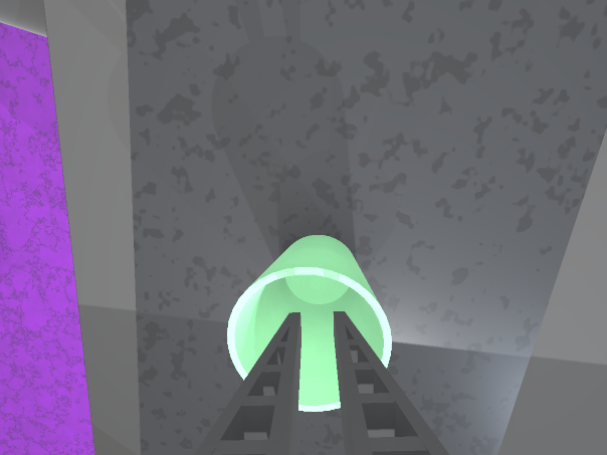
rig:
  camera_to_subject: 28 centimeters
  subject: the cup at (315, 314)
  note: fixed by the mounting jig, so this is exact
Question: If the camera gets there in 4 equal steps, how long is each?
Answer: It works out to 7 centimeters.

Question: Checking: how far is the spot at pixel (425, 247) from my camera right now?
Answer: It's 27.7 centimeters away.

